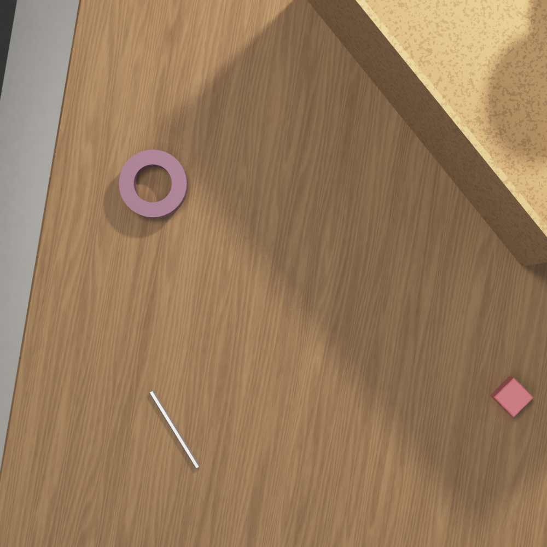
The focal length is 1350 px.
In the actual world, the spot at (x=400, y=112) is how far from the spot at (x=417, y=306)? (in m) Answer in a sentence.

A string stretched from the spot at (x=400, y=112) to the spot at (x=417, y=306) would measure 0.164 m.

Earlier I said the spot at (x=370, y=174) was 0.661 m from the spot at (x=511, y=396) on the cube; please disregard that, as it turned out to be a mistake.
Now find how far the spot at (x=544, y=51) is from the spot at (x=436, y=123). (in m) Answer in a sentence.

The straight-line distance between the spot at (x=436, y=123) and the spot at (x=544, y=51) is 0.169 m.

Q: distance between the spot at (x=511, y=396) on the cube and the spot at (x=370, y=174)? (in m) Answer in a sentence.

In the real scene, the spot at (x=511, y=396) on the cube and the spot at (x=370, y=174) are separated by 0.222 m, point to point.

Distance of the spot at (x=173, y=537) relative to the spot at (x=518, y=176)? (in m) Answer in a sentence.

In the real scene, the spot at (x=518, y=176) and the spot at (x=173, y=537) are separated by 0.424 m, point to point.

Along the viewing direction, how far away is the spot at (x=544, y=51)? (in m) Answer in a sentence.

Along the camera's viewing axis, the spot at (x=544, y=51) is 1.149 m out.

